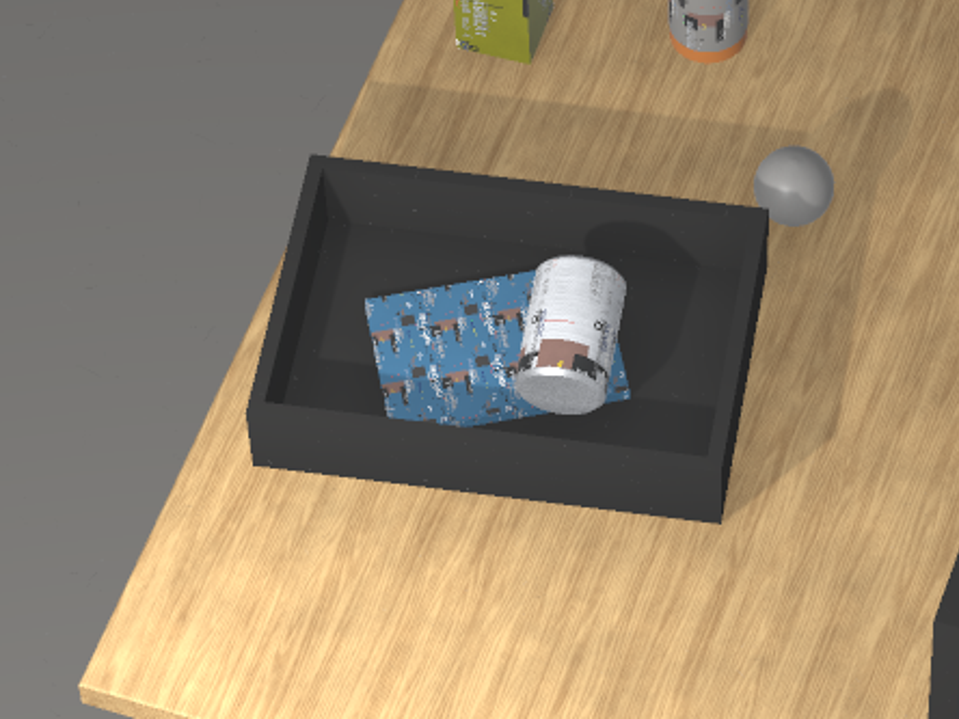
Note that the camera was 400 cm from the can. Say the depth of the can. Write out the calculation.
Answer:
Distance ≈ 400.0 cm (your figure)
So the depth is 400.0 cm.
